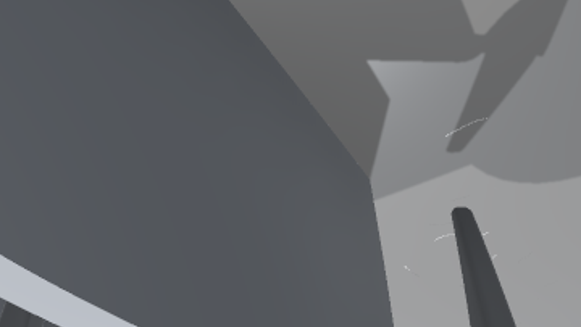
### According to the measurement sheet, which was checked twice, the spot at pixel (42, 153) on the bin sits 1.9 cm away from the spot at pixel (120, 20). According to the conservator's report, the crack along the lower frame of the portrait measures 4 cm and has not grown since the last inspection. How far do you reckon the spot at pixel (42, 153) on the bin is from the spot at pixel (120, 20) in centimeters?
1.9 cm

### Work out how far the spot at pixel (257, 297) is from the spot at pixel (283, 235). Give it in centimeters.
1.2 cm

